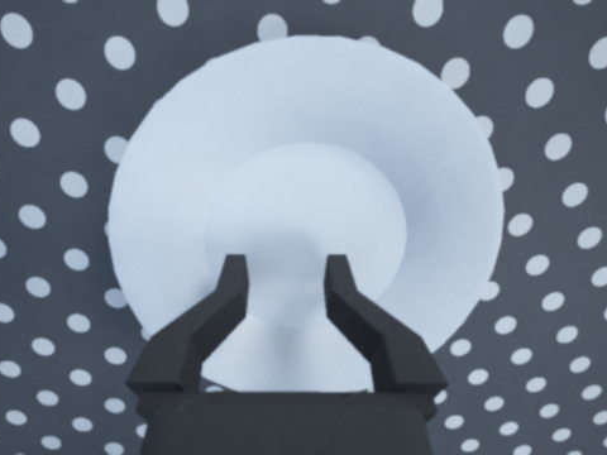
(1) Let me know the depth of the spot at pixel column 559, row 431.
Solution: Approximately 201 millimetres.
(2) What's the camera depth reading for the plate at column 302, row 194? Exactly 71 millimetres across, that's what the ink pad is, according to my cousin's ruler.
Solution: Approximately 130 millimetres.
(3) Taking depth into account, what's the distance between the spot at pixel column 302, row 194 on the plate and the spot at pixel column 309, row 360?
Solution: Approximately 79 millimetres.
